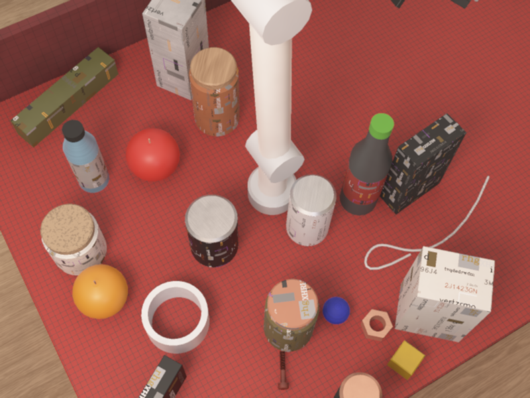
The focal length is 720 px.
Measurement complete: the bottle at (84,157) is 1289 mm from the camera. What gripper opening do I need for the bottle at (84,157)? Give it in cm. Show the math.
Depth = 128.9 cm (as stated)
Edges: (69, 161), (98, 150)
Span in pixels = sqrt((98 - 69)^2 + (161 - 150)^2) = 31 px
Physical span = depth * span in pixels / focal length = 128.9 * 31 / 720 = 5.5 cm
